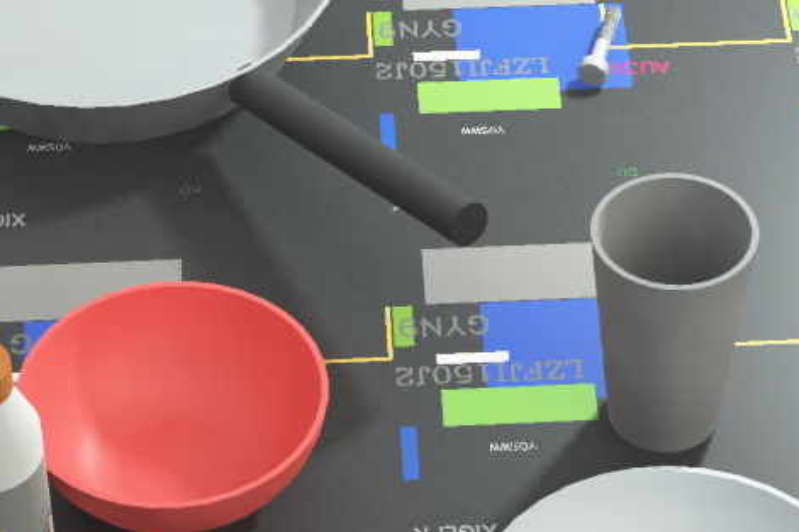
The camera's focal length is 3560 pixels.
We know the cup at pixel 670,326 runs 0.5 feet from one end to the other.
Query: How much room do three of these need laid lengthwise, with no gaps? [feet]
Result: That would be 1.5 feet.
